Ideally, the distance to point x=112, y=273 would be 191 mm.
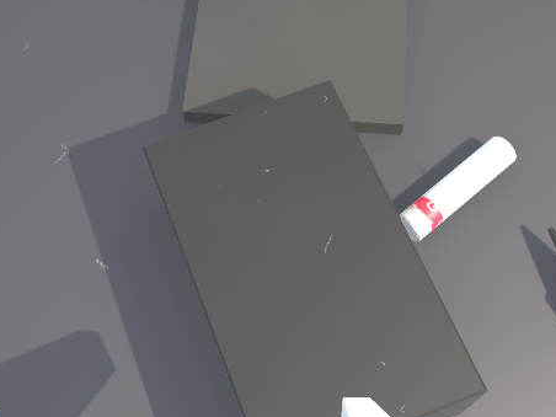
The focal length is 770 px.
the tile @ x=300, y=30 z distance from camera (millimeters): 278
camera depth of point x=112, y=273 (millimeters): 249
